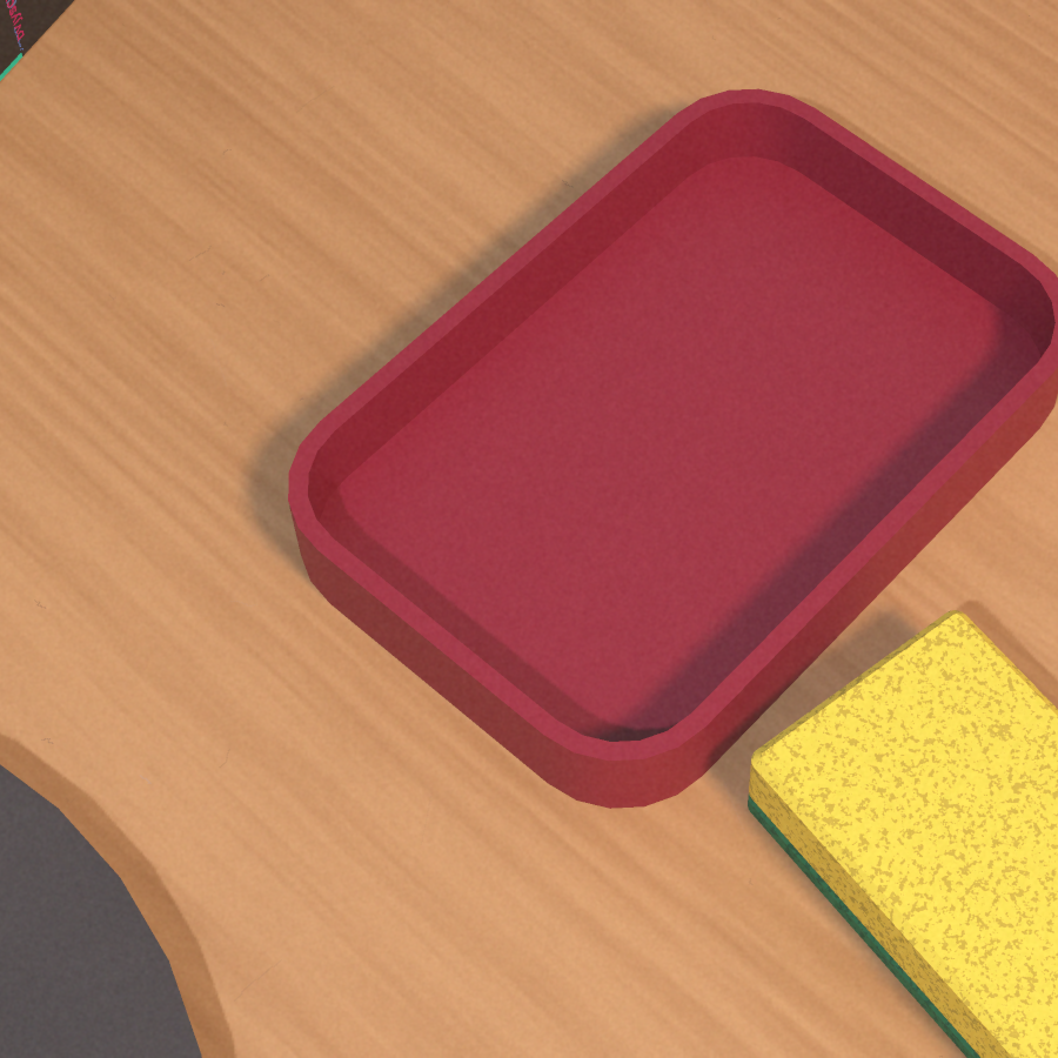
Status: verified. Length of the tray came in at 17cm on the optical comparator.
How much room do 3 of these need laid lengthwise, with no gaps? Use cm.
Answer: 51cm
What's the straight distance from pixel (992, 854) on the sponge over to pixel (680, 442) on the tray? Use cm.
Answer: 13.1cm
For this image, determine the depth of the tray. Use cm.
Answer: 57.7cm
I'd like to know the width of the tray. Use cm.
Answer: 11.7cm
